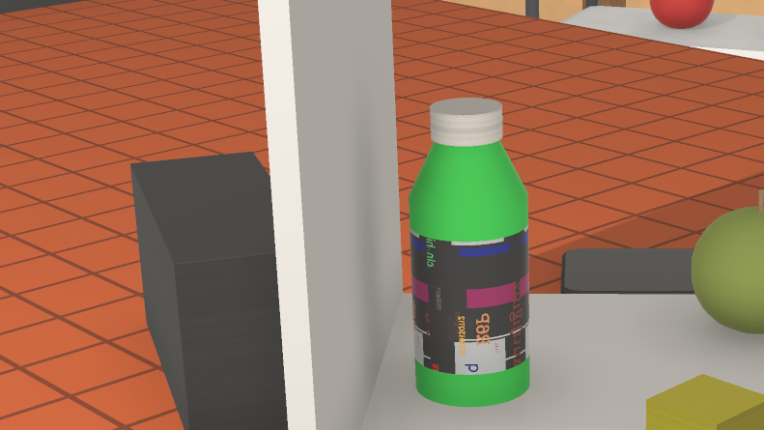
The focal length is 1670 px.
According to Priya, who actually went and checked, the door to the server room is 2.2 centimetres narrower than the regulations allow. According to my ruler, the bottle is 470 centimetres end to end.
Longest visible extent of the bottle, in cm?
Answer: Roughly 13 centimetres. The 470 centimetres figure must have the wrong number or unit.
